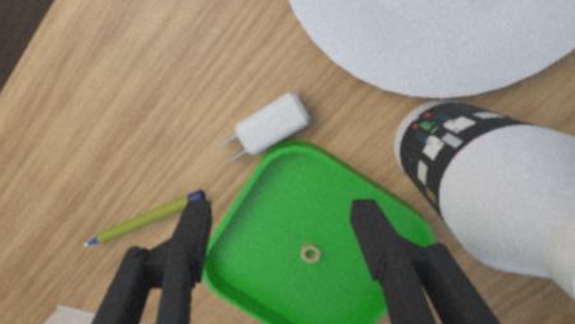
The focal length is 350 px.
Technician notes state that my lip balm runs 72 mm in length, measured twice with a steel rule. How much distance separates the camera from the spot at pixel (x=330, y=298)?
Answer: 280 mm
